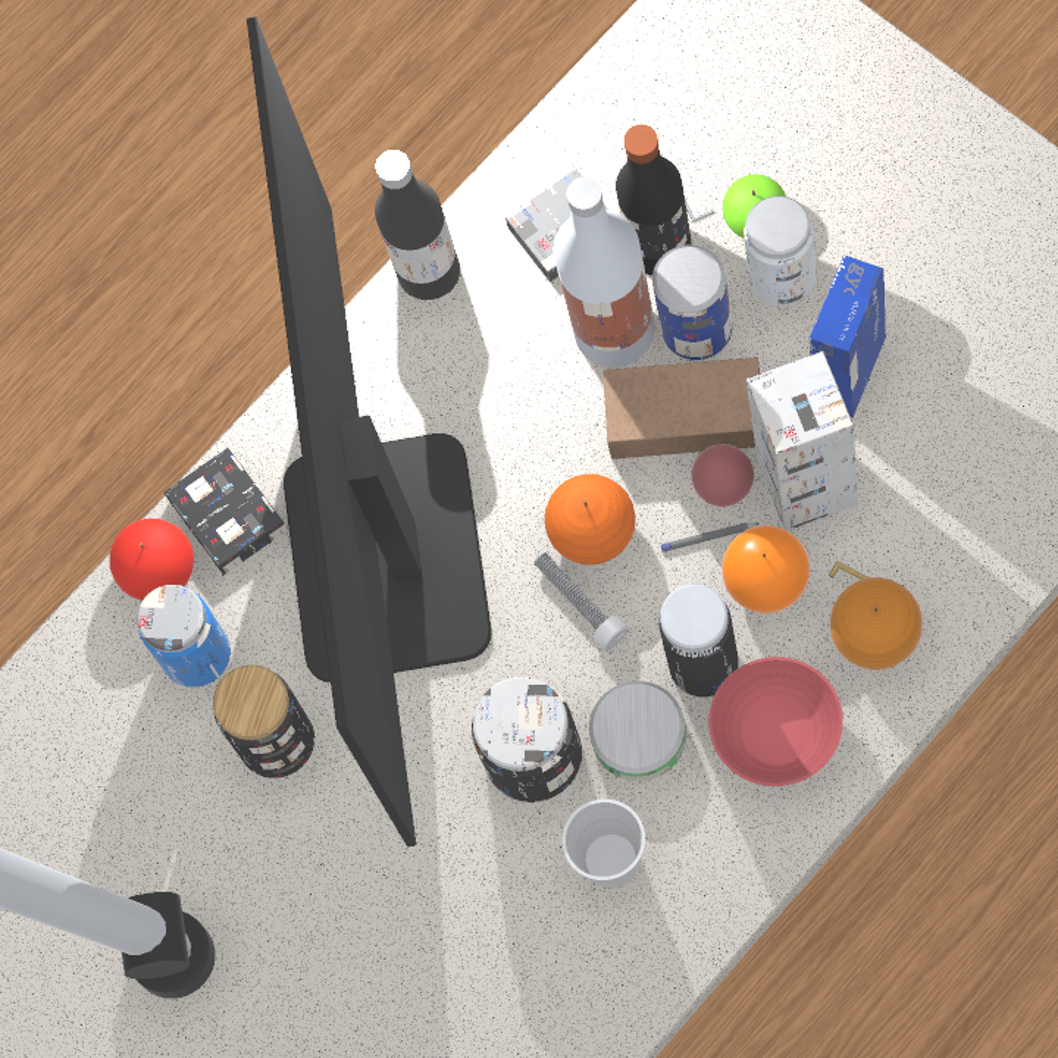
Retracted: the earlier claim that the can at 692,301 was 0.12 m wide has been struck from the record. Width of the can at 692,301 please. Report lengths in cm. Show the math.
Depth ≈ 305.6 cm
Edge pixels: (657, 307), (727, 297)
Size in pixels = √((727 − 657)² + (307 − 297)²) = 71 px
Focal length ≈ 3420 px
Physical size = depth × size in pixels ÷ focal length = 305.6 × 71 ÷ 3420 = 6.3 cm
